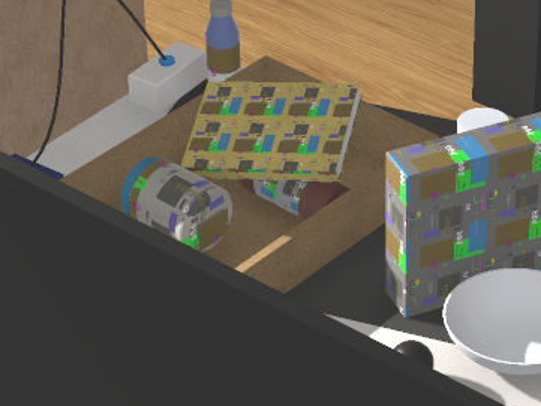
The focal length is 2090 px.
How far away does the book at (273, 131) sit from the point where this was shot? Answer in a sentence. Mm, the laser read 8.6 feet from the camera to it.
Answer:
The camera sees the book at (273, 131) at a depth of 8.6 feet.
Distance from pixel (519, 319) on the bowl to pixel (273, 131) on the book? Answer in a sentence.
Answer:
Taking depth into account, pixel (273, 131) on the book and pixel (519, 319) on the bowl are 1.3 feet apart.
